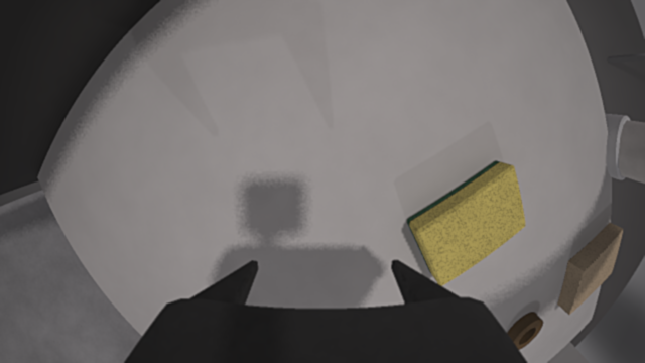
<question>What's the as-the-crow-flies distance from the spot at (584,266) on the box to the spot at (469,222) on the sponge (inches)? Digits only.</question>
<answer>9.6</answer>
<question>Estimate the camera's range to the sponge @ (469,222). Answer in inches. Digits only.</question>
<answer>6.1</answer>
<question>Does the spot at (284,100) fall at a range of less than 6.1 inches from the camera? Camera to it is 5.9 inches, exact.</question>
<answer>Yep.</answer>
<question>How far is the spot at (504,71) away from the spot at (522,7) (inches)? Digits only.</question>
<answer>3</answer>
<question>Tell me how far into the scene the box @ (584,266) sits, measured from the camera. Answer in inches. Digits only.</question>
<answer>6.6</answer>
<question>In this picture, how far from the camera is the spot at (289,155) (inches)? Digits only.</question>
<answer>6.2</answer>
